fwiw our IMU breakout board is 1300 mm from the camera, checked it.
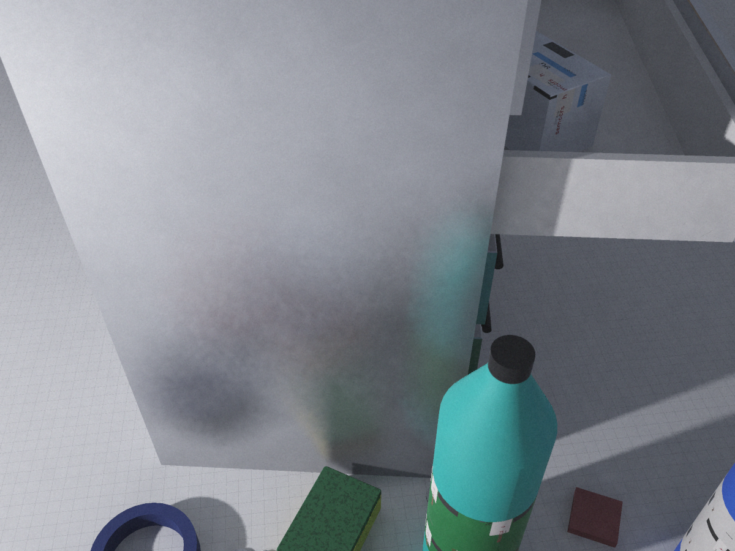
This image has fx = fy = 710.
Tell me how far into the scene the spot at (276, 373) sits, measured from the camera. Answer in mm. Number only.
638
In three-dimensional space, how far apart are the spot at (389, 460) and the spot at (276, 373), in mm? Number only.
174
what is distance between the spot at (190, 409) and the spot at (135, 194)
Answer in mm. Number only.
264
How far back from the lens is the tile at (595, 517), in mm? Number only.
710
